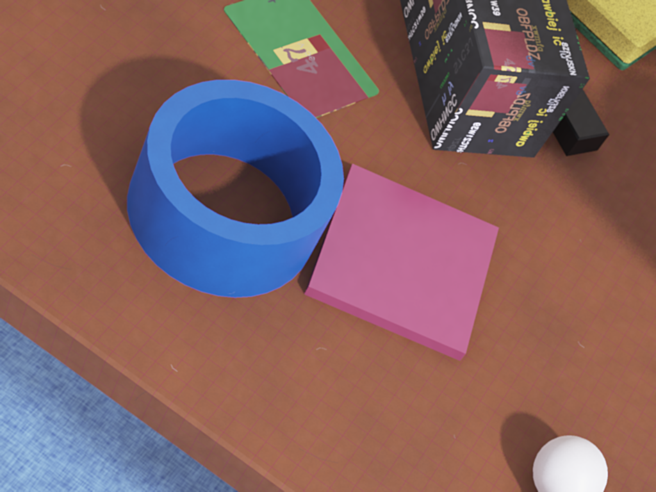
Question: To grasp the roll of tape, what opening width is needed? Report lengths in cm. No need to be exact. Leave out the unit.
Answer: 10

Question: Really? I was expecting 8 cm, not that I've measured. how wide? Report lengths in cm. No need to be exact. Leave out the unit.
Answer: 10

